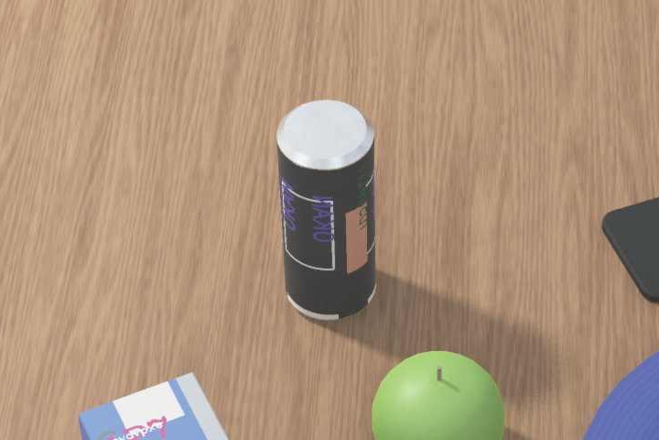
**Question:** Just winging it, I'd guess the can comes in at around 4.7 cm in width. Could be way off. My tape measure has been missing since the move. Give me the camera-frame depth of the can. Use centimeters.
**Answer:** 118.2 cm

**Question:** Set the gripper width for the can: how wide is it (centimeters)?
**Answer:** 5.2 cm

